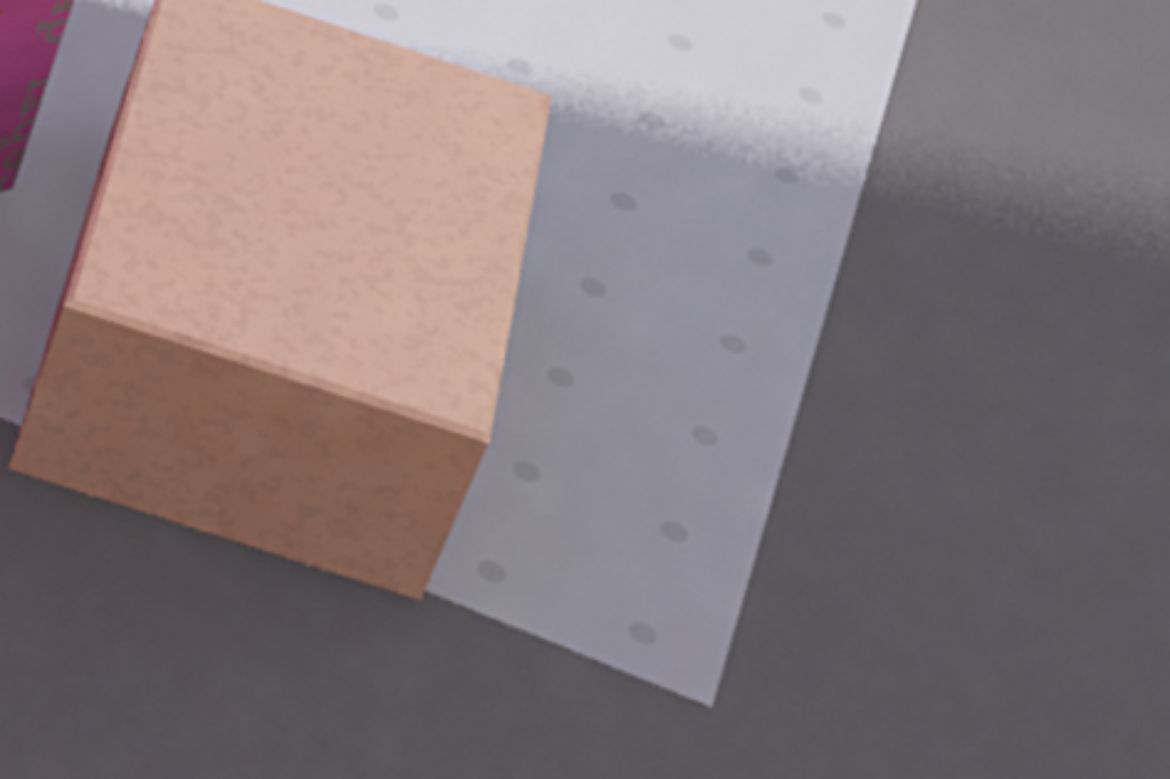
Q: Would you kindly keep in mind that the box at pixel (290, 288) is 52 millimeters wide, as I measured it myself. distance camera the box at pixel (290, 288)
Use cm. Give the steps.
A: True span ≈ 5.2 cm (given)
Edge pixels: (85, 218), (502, 351)
Span in the image = sqrt((502 - 85)^2 + (351 - 218)^2) = 438 px
Focal length ≈ 4700 px
Depth = focal length * true span / span in the image = 4700 * 5.2 / 438 = 55.8 cm
